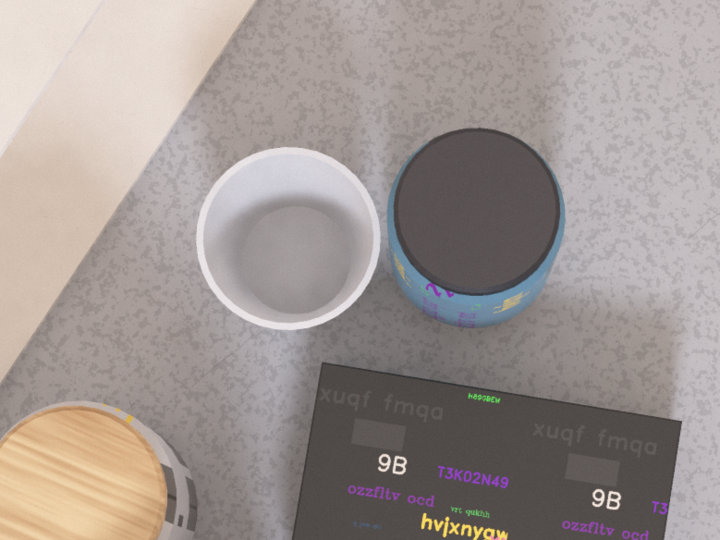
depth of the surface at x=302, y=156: 125.1 cm.
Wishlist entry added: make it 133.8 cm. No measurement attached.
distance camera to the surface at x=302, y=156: 125.1 cm.
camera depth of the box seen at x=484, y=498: 125.5 cm.
